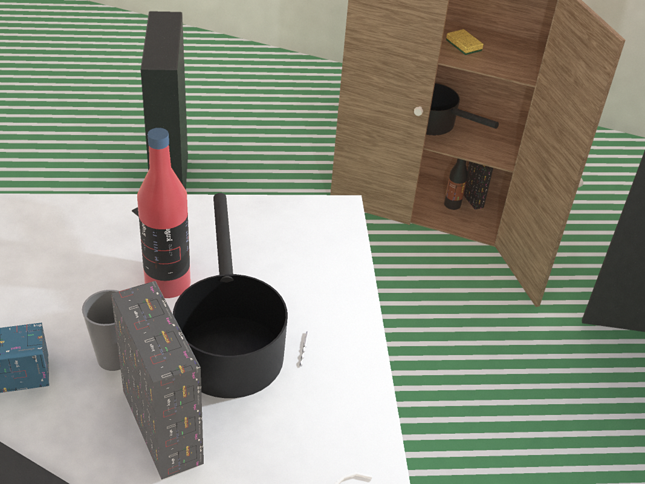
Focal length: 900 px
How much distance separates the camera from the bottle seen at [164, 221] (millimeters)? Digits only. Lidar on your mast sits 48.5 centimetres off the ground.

1376

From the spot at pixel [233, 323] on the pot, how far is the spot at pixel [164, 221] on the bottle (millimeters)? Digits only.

203

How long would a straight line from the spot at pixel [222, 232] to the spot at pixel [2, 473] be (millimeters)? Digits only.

486

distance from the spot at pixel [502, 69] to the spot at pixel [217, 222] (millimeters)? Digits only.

1472

